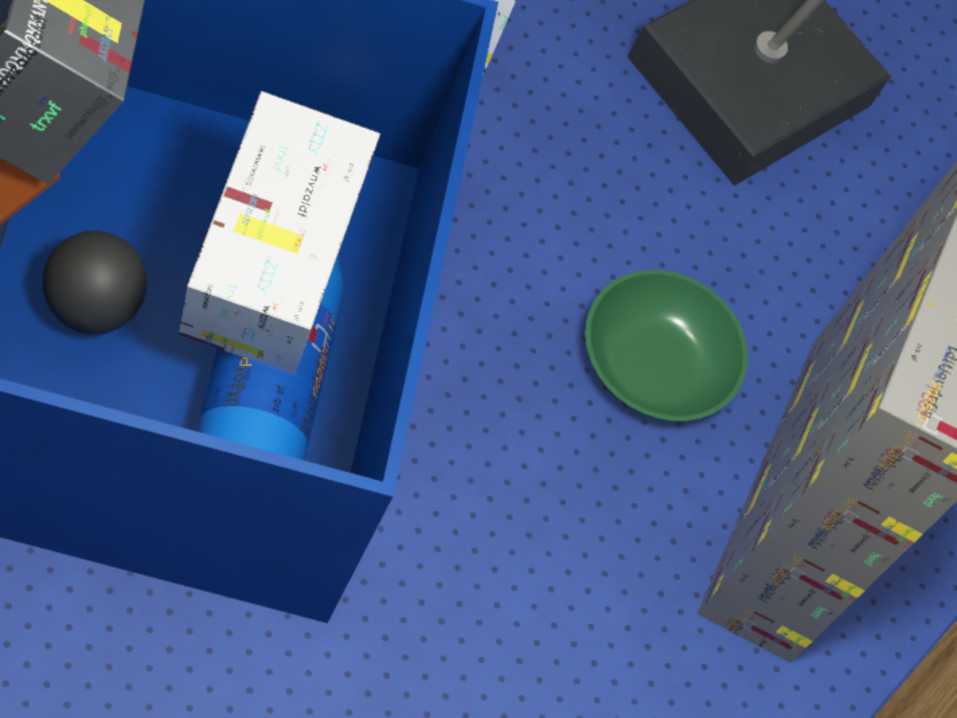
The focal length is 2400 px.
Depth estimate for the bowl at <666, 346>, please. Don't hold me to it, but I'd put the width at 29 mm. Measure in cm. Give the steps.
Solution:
Real span ≈ 9.5 cm
Endpoints: (586, 345), (745, 345)
Span in pixels = 745 − 586 = 159 px
Depth = focal length × real span ÷ span in pixels = 2400 × 9.5 ÷ 159 = 143.4 cm
